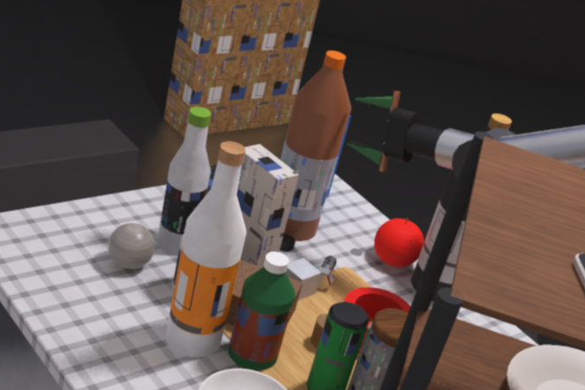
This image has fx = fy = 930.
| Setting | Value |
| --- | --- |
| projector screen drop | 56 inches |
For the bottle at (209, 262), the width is 3 inches.
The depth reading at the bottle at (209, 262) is 46 inches.
